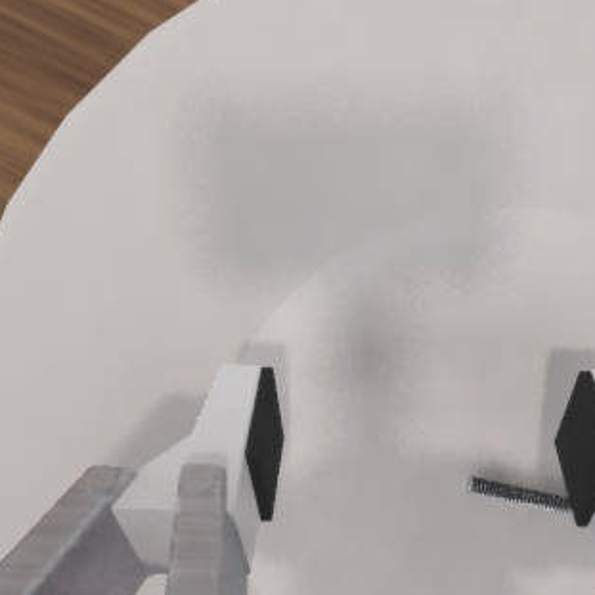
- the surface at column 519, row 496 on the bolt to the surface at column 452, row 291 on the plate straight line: 5.1 cm.
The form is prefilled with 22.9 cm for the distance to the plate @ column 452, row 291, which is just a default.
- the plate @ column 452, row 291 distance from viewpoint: 12.4 cm.
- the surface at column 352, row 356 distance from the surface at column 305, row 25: 6.8 cm.
